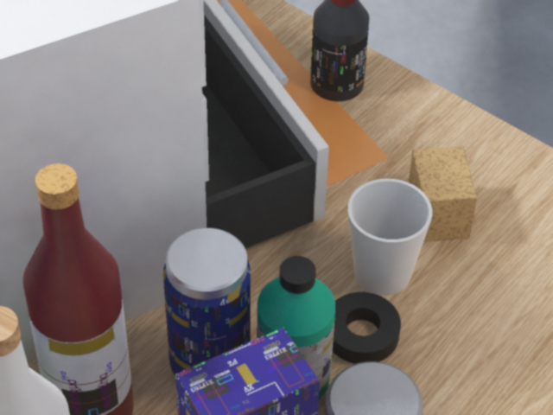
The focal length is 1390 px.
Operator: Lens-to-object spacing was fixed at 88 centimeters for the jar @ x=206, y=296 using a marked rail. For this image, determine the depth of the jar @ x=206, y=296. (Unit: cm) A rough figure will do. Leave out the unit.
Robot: 88
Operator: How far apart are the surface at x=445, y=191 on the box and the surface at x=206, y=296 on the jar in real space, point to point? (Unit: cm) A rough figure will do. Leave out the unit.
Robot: 23
